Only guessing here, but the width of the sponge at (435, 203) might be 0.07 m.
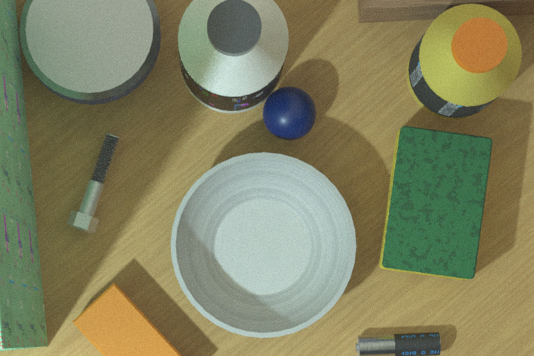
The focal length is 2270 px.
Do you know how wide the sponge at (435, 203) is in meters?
0.06 m

